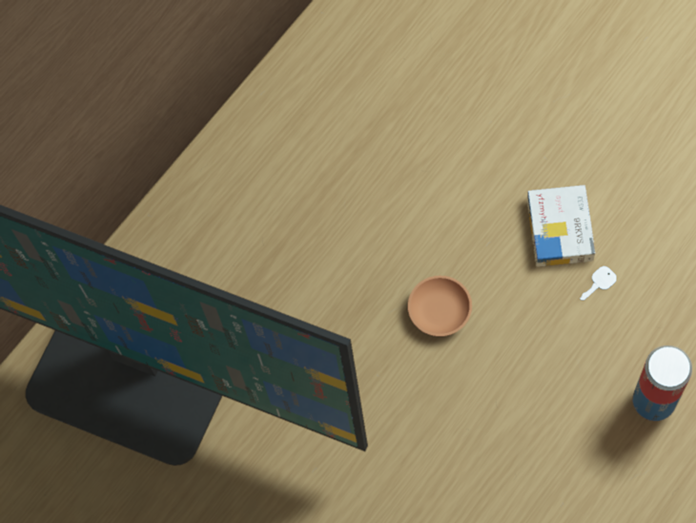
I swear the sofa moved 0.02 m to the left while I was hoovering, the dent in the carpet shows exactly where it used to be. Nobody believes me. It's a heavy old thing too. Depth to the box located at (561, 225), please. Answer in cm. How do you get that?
Physical size ≈ 7.3 cm
Edge pixels: (531, 230), (589, 222)
Apparent size = sqrt((589 - 531)^2 + (230 - 222)^2) = 59 px
Focal length ≈ 1630 px
Depth = focal length * physical size / apparent size = 1630 * 7.3 / 59 = 201.7 cm
